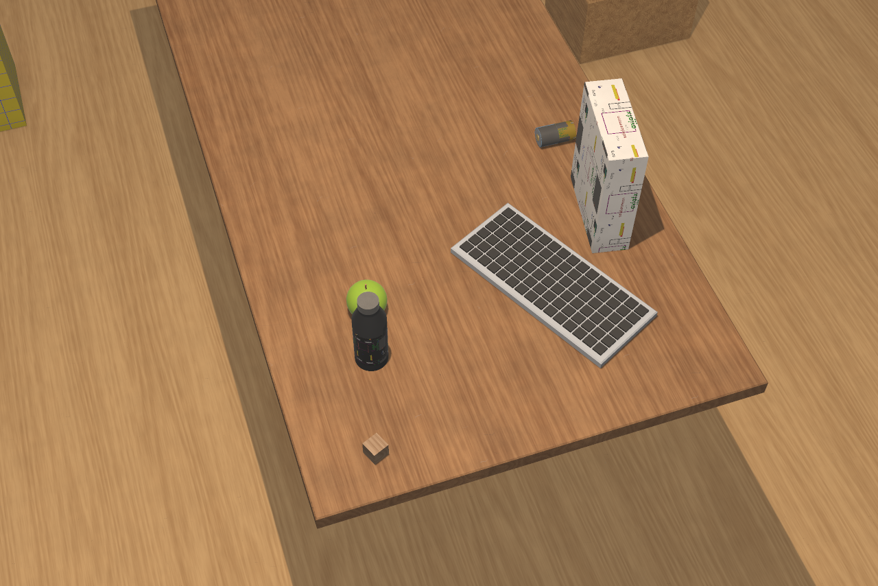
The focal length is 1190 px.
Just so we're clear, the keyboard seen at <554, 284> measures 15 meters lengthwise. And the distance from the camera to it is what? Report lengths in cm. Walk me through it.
15 meters can't be right, so I'll go by the picture.
Physical span ≈ 29.8 cm
Edge pixels: (480, 225), (629, 340)
Apparent span = √((629 - 480)² + (340 - 225)²) = 188 px
Distance = focal length × physical span / apparent span = 1190 × 29.8 / 188 = 188.6 cm
